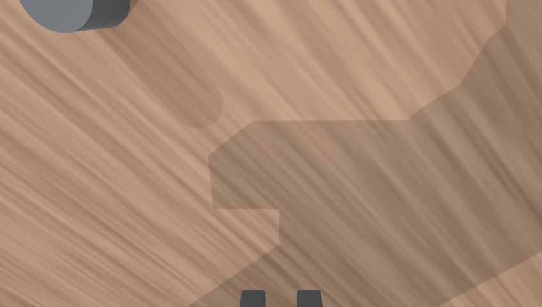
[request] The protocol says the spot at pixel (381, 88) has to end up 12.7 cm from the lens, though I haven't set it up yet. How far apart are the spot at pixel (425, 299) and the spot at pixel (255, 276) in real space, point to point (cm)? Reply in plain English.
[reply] That's roughly 8.9 cm.
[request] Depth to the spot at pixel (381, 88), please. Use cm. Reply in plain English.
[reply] Around 12.3 cm.
